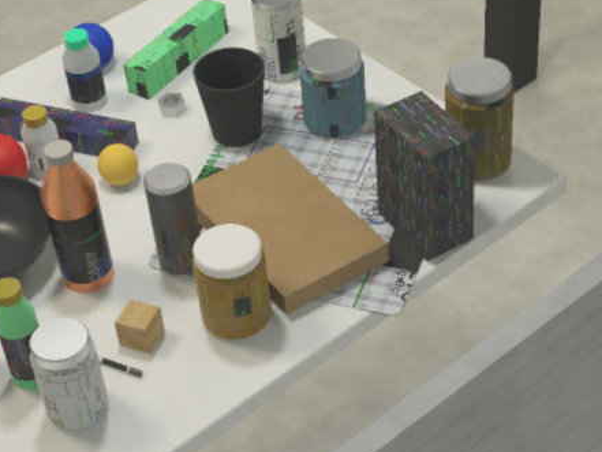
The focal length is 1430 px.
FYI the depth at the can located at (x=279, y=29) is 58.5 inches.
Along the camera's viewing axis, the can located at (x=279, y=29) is 58.5 inches out.
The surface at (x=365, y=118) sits 57.7 inches from the camera.
